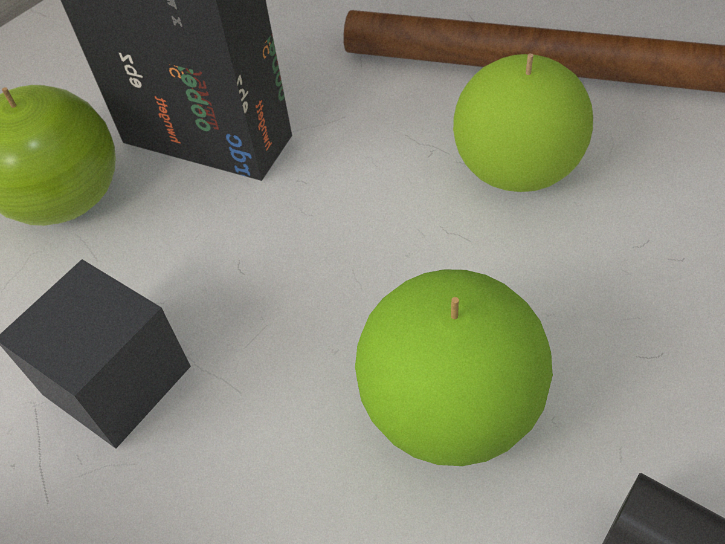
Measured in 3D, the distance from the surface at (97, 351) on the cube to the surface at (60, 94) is 0.15 metres.
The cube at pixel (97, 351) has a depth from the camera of 0.3 metres.
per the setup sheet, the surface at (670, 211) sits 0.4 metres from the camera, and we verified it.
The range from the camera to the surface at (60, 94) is 0.39 metres.
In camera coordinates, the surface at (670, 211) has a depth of 0.4 metres.
